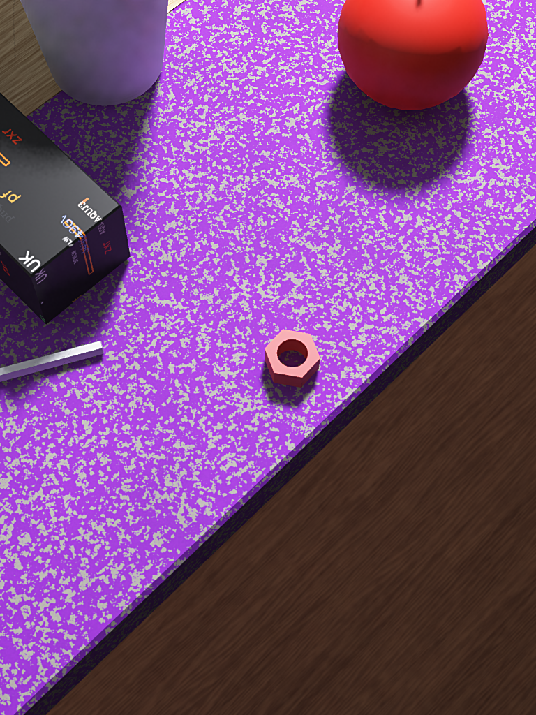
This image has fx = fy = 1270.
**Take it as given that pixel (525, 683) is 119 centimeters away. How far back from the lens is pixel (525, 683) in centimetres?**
119

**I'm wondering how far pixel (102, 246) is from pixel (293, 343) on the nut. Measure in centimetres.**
9

